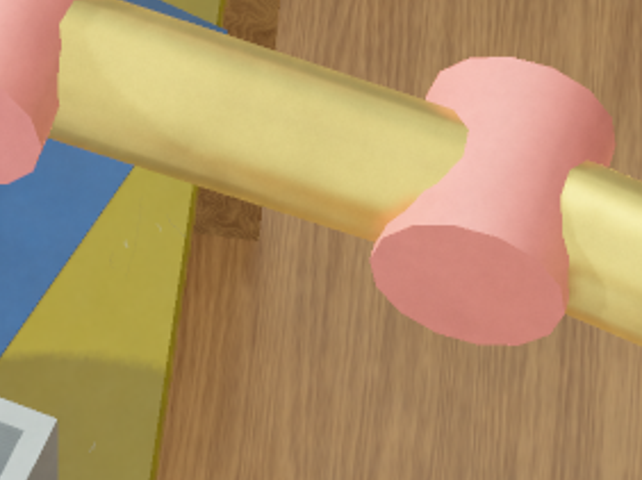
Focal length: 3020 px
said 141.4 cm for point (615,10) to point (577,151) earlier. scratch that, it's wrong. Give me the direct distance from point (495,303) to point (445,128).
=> 6.3 cm.
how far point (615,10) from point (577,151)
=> 163.1 cm.
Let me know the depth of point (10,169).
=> 101.2 cm.
